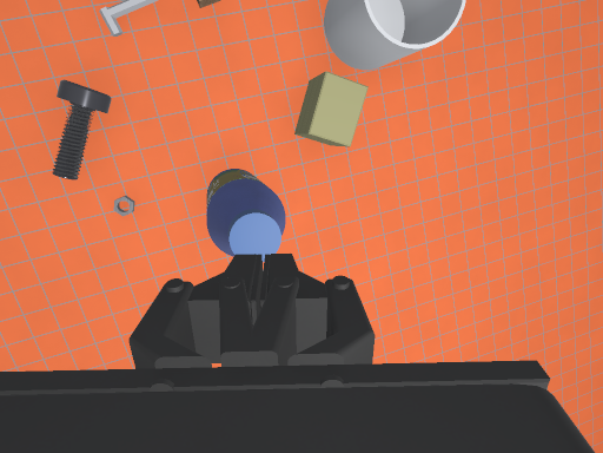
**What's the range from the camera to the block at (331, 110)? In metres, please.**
0.334m

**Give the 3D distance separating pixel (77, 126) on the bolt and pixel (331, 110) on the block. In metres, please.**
0.209m

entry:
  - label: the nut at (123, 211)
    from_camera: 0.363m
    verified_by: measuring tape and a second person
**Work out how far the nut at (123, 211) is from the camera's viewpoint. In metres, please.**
0.363m

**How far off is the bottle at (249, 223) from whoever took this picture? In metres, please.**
0.224m

